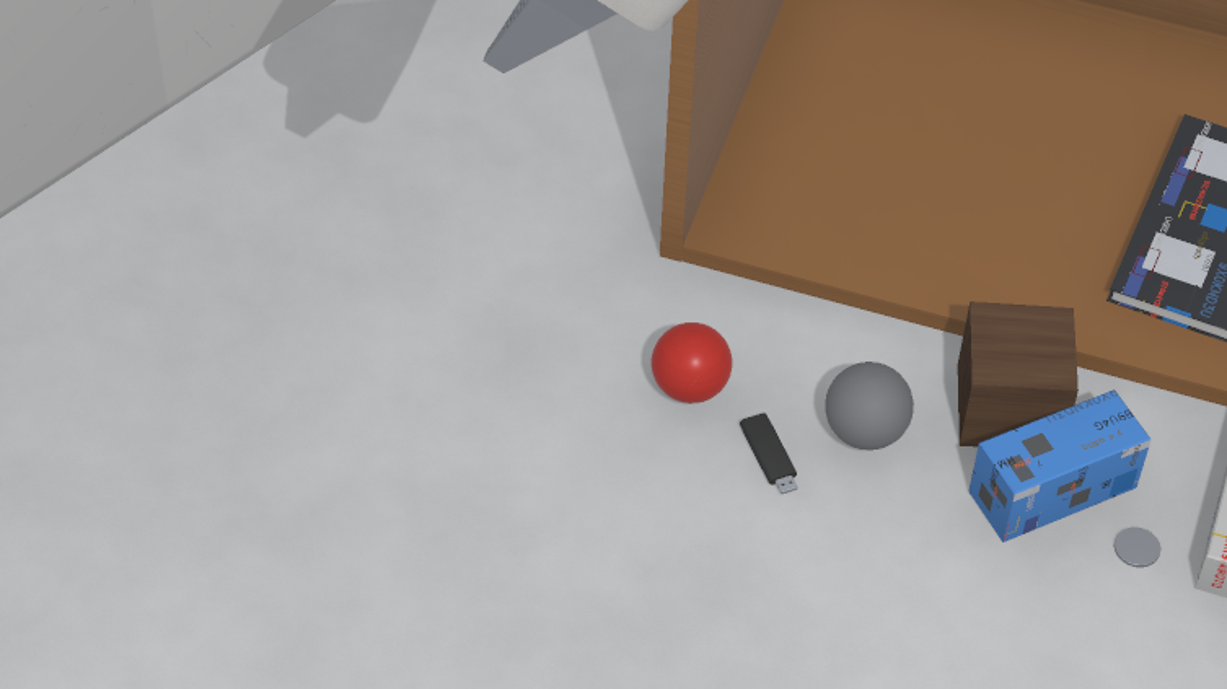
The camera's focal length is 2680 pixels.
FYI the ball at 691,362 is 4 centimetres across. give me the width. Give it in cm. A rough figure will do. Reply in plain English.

Based on your figure, 4 centimetres.

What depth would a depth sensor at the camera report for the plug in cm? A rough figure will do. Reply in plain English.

134 centimetres.

